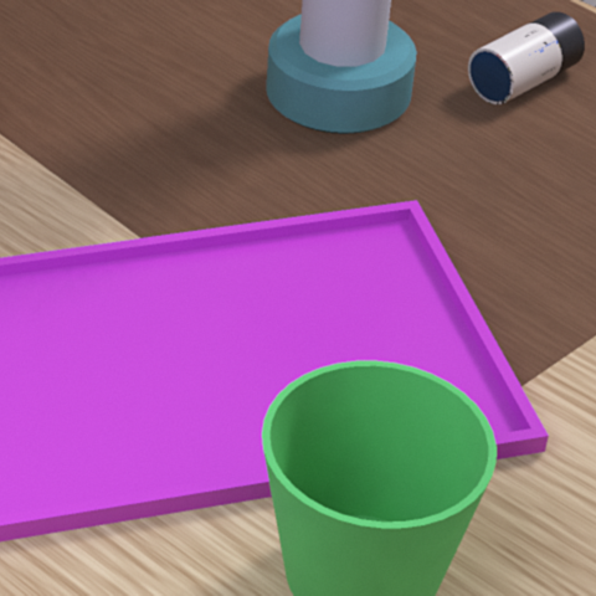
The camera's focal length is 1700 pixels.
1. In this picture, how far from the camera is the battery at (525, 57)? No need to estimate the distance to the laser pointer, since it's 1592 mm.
approximately 932 mm
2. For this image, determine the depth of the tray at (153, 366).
approximately 781 mm
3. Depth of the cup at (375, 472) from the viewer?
approximately 700 mm
